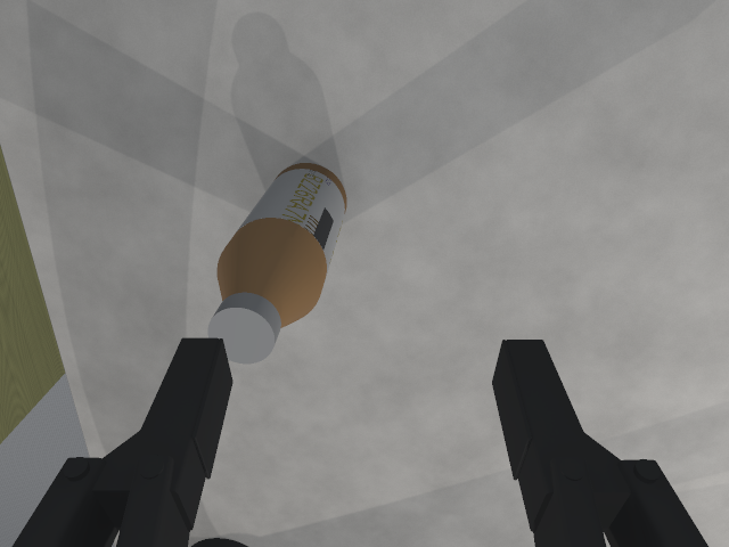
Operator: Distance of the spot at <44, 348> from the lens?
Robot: Its depth is about 0.901m.
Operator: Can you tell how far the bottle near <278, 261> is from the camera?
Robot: Around 0.261m.
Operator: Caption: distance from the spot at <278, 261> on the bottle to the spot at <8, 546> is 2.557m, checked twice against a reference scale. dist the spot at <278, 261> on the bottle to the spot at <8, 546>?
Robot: It's 2.557m, as stated.
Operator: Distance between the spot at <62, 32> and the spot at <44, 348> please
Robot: It comes to 0.705m.
